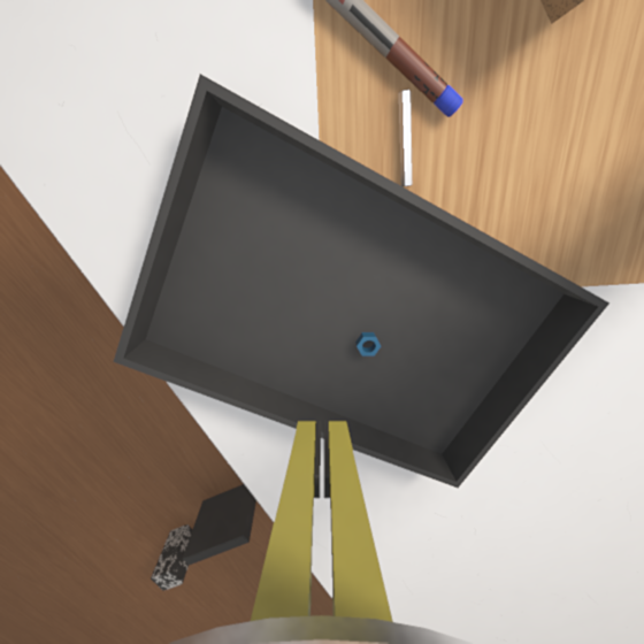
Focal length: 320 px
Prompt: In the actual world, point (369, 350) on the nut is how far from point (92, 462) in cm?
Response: Estimated: 171.7 cm.

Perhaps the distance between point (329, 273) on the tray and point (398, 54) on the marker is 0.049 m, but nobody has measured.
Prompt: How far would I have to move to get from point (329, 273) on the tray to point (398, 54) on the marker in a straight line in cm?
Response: About 13.1 cm, straight-line.

